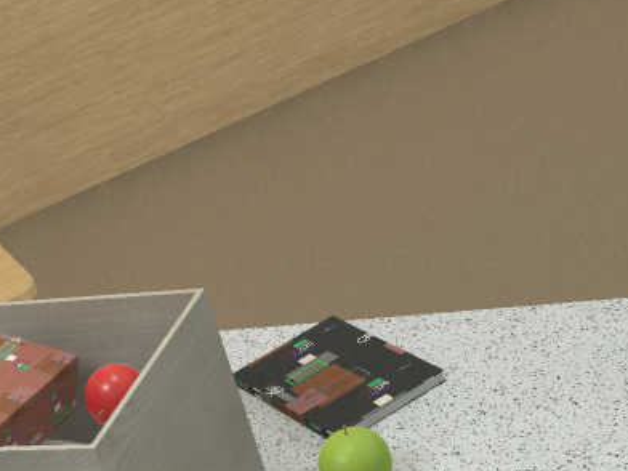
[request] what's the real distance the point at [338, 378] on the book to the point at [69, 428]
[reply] ~1 foot
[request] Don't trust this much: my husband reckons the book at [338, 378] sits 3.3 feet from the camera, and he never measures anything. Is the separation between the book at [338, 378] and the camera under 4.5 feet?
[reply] no
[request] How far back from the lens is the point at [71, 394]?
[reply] ~5.9 feet
